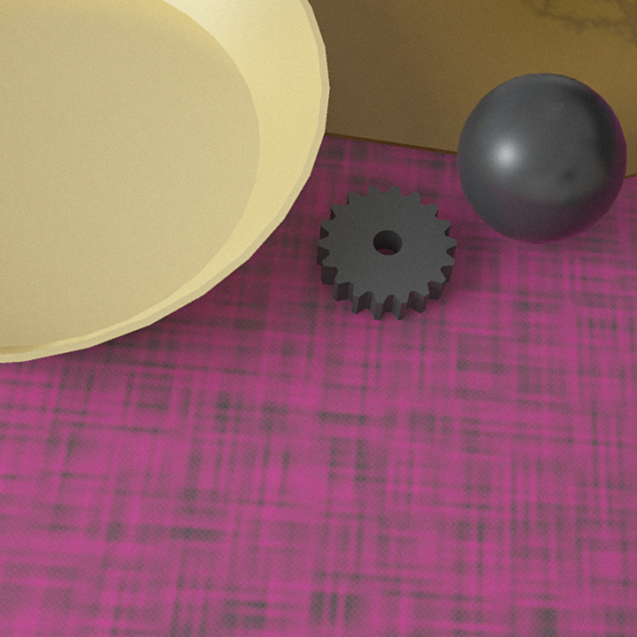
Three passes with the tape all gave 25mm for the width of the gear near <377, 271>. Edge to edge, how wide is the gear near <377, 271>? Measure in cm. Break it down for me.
Physical size = 2.5 cm, as given
No estimate is needed, so the answer is 2.5 cm.
